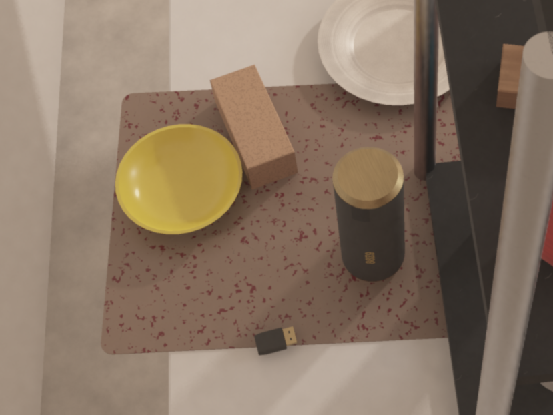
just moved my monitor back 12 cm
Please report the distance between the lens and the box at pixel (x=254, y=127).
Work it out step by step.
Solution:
Actual size ≈ 10.6 cm
Edge pixels: (232, 73), (277, 180)
Size in the image = √((277 − 232)² + (180 − 73)²) = 116 px
Focal length ≈ 1190 px
Depth = focal length × actual size ÷ size in the image = 1190 × 10.6 ÷ 116 = 108.7 cm
